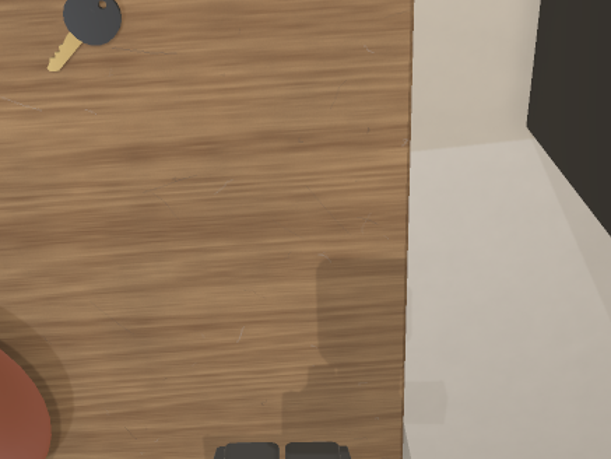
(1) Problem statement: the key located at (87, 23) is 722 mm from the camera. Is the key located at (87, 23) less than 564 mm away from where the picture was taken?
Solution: nope
